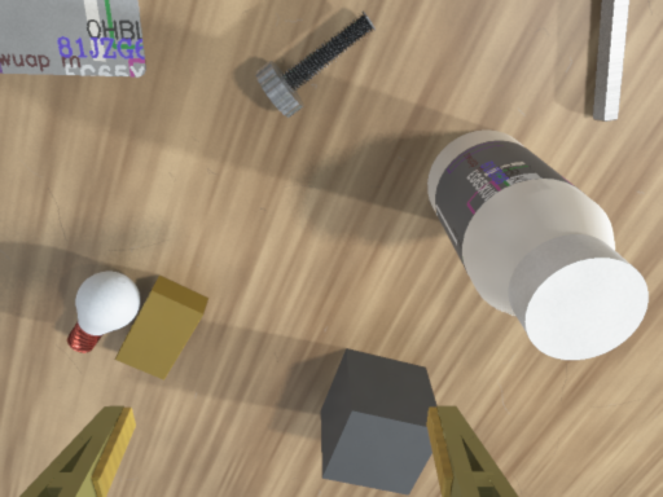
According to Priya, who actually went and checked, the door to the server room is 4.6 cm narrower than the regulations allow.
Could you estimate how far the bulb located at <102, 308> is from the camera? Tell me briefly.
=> 20.8 cm, roughly.
